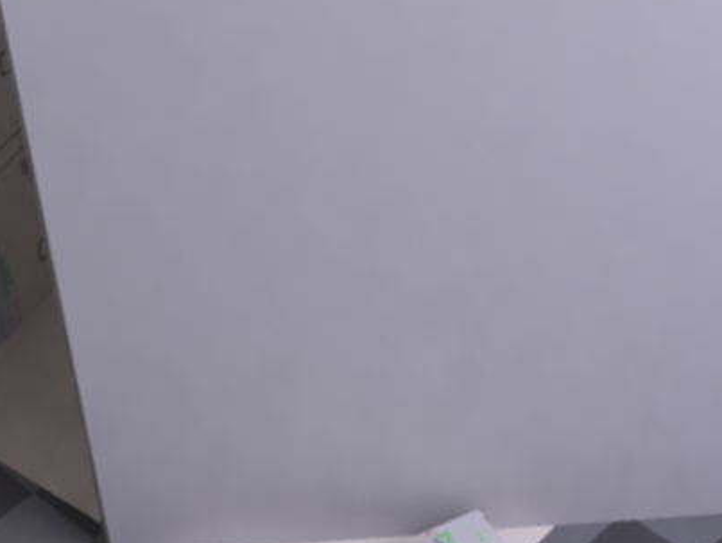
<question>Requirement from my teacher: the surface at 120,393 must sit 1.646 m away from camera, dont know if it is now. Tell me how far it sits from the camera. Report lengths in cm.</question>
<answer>124.4 cm.</answer>
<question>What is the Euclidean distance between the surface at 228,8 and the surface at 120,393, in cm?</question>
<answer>22 cm.</answer>
